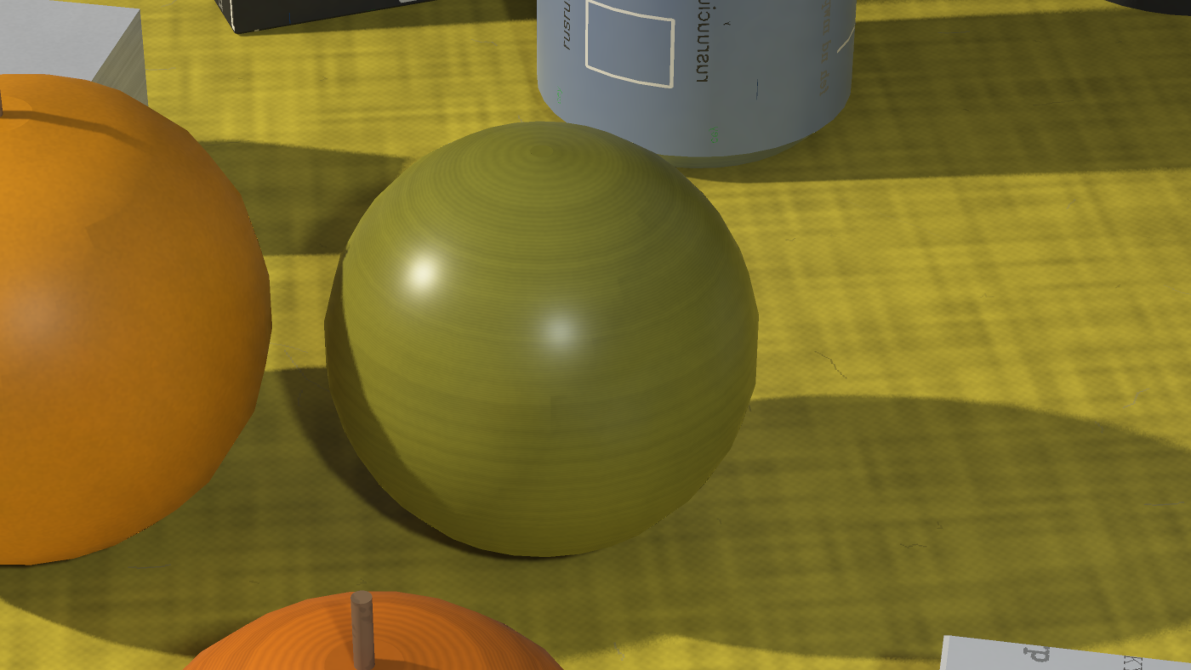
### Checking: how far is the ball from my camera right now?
43.1cm

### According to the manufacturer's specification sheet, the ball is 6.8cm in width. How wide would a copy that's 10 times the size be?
68cm

